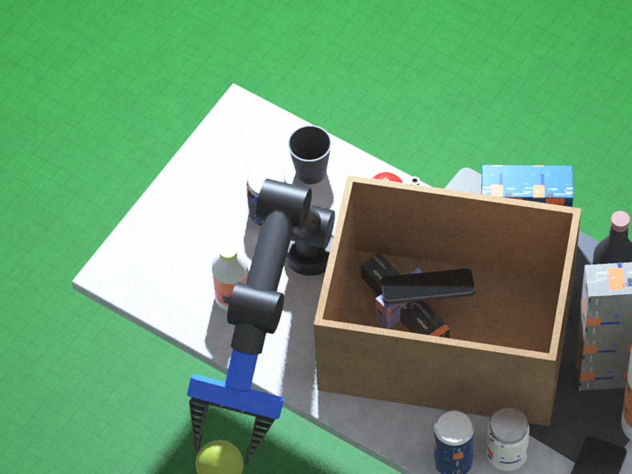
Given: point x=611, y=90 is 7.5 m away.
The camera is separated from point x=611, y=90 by 7.5 m.
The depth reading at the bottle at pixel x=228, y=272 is 6.01 m.
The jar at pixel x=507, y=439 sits 5.78 m from the camera.
